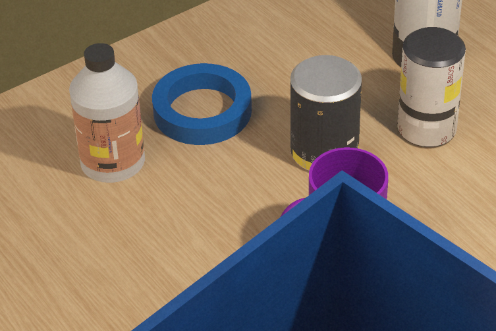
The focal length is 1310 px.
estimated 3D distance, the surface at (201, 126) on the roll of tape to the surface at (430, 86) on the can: 25 centimetres
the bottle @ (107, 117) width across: 7 centimetres
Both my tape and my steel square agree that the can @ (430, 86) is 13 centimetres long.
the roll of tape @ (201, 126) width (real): 11 centimetres
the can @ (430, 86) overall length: 13 centimetres
